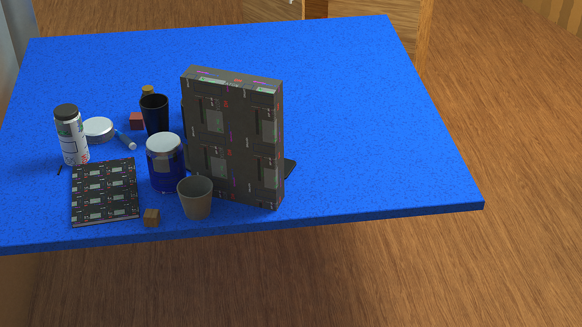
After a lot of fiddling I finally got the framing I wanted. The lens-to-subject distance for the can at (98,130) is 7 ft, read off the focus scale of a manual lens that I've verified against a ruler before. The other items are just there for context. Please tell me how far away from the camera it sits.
It's 7 ft away.

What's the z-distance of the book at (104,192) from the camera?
6.4 ft.

